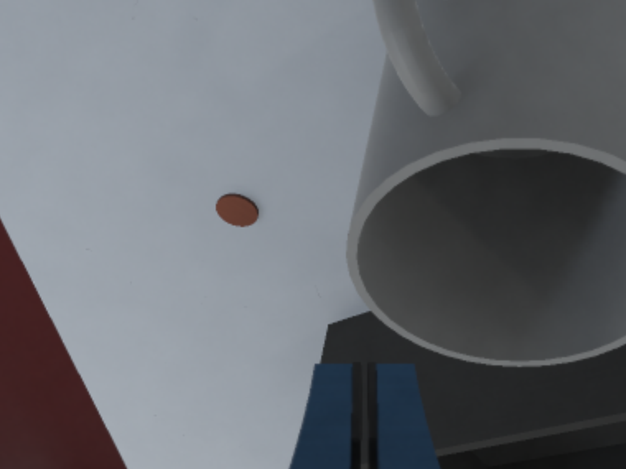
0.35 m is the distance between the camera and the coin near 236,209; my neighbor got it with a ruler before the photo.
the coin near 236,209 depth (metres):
0.35
